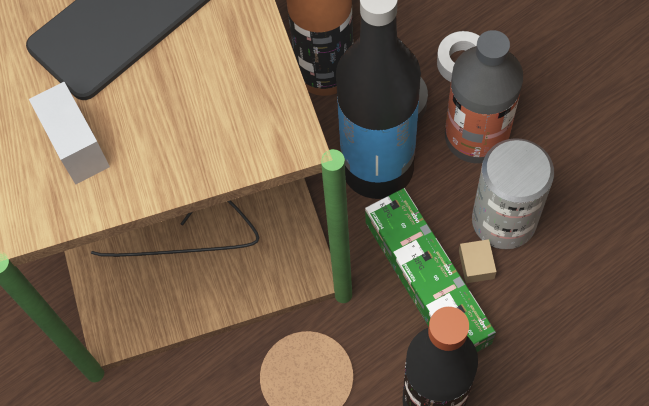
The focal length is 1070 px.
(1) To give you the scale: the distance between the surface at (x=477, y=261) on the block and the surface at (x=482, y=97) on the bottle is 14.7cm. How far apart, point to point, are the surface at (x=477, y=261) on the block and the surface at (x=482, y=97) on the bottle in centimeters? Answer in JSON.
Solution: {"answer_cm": 14.7}
